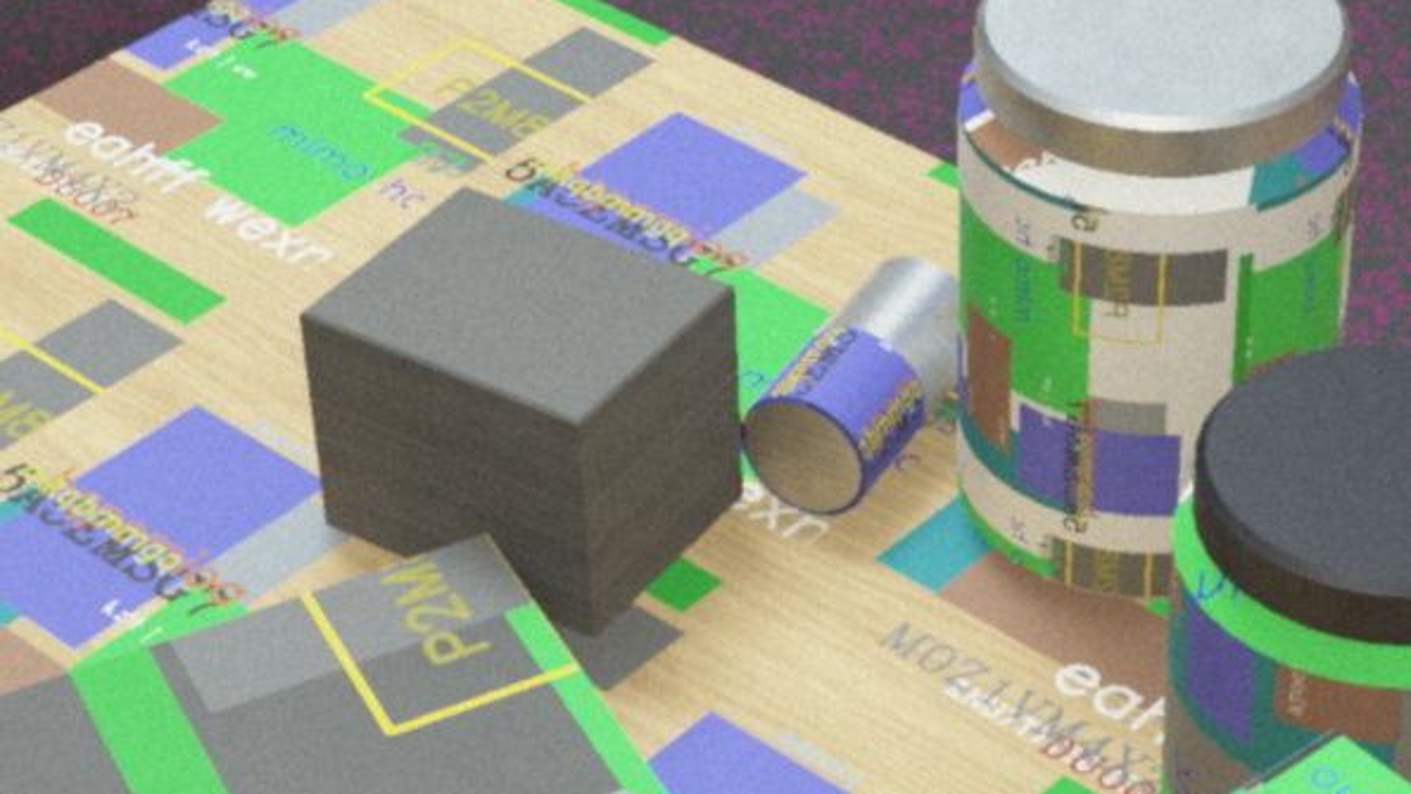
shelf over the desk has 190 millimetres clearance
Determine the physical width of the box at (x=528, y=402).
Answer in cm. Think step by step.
Depth ≈ 80.3 cm
Edges: (464, 539), (594, 233)
Apparent size = √((594 - 464)² + (539 - 233)²) = 332 px
Focal length ≈ 3610 px
Real size = depth × apparent size / focal length = 80.3 × 332 / 3610 = 7.4 cm
